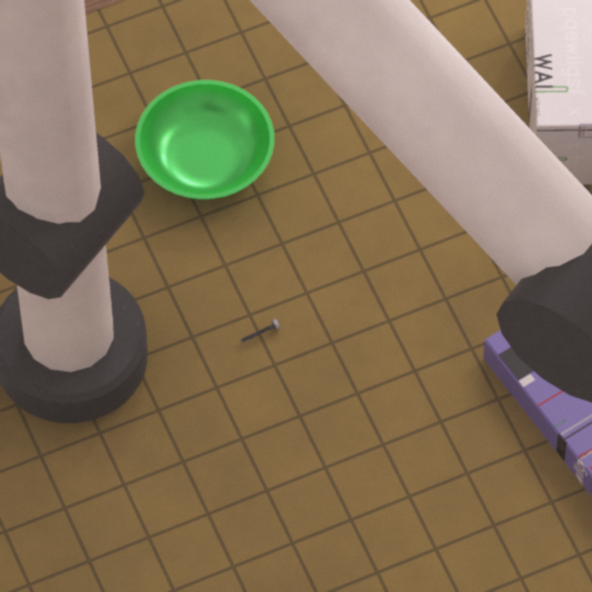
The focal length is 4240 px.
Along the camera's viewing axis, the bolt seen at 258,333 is 2.66 m out.
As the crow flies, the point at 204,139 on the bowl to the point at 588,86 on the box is 0.25 m.
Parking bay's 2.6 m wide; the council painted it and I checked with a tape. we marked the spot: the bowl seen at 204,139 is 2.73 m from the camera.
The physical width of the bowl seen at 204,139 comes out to 0.09 m.
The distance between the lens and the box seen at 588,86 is 2.68 m.
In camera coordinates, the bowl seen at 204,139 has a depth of 2.73 m.
